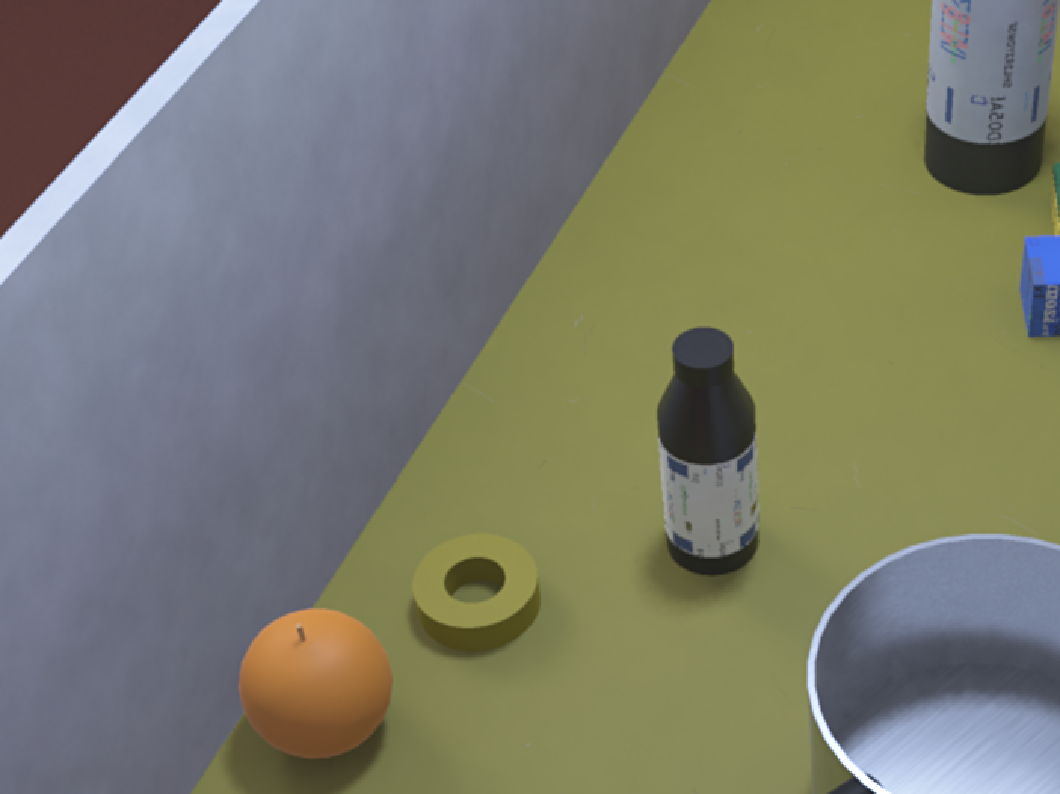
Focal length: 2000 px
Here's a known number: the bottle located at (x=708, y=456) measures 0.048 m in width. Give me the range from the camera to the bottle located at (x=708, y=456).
Roughly 1 m

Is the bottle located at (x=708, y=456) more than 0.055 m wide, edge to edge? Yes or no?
No

